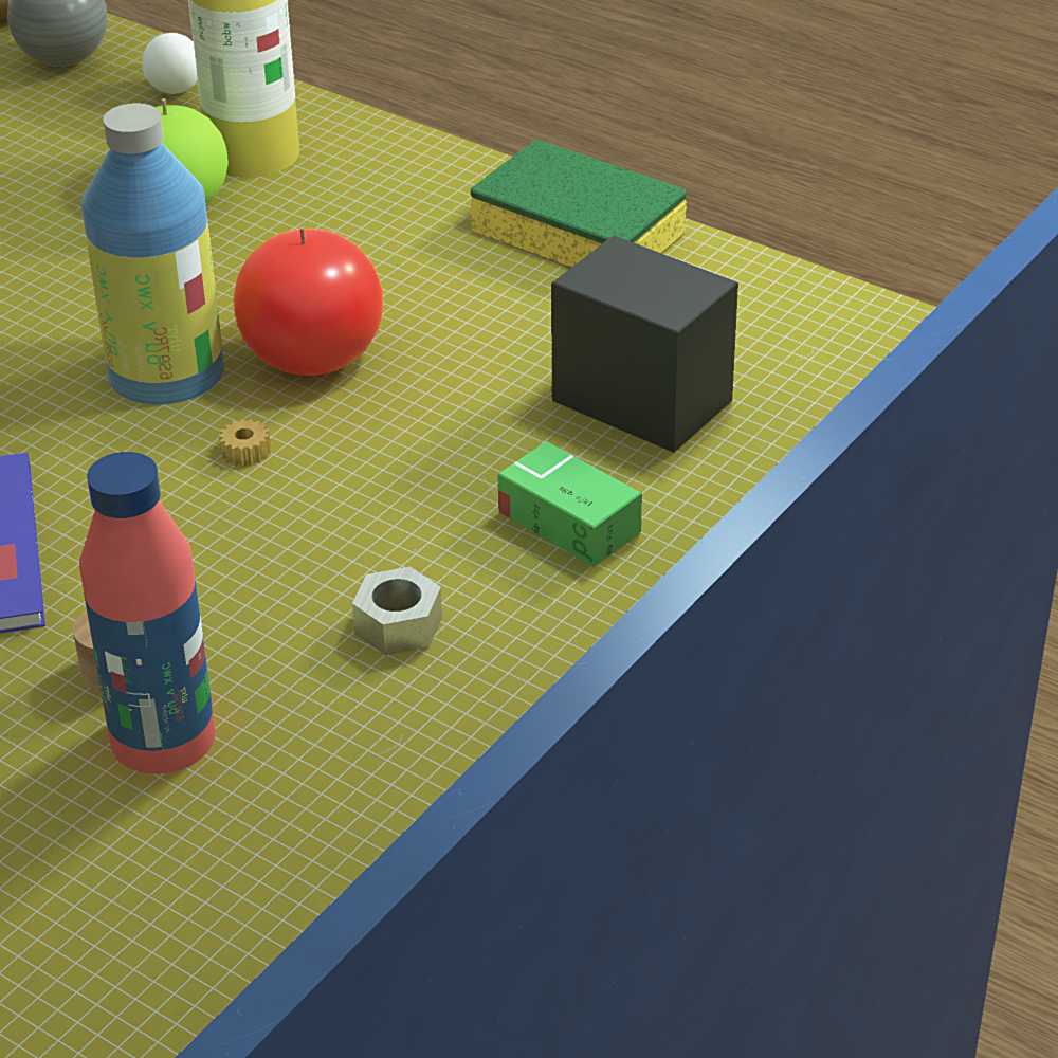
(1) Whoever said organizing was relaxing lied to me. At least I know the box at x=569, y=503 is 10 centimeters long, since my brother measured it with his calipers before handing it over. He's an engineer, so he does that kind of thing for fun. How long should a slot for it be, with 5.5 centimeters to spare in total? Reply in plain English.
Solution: That comes to 15.5 centimeters.
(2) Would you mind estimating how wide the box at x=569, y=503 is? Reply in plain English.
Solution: Edge to edge, the box at x=569, y=503 spans 6.1 centimeters.
